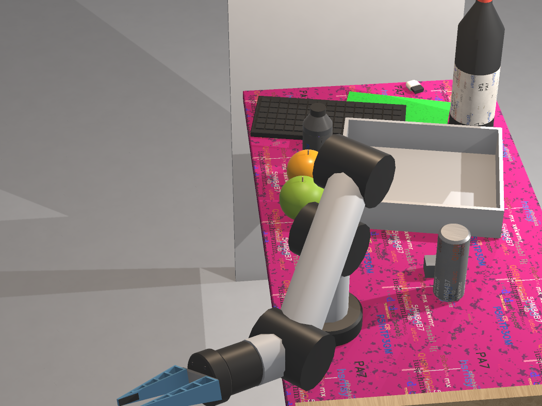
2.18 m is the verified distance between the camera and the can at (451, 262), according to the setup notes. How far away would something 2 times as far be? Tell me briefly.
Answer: That would be 4.36 m.
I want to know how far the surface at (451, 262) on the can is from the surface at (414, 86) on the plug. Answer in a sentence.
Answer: The 3D distance between the surface at (451, 262) on the can and the surface at (414, 86) on the plug comes to 0.66 m.
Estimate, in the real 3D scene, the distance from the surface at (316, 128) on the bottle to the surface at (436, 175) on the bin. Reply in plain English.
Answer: Straight-line distance, the surface at (316, 128) on the bottle to the surface at (436, 175) on the bin: 0.25 m.
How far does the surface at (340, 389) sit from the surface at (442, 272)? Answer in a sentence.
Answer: The vector from the surface at (442, 272) to the surface at (340, 389) has a length of 0.28 m.
